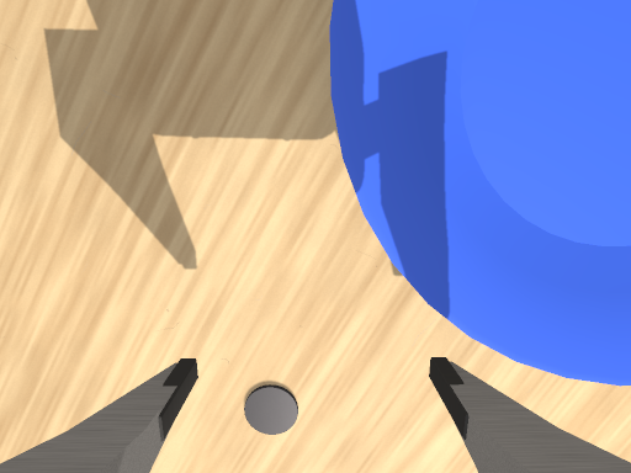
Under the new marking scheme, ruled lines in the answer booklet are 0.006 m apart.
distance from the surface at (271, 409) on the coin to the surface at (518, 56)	0.18 m
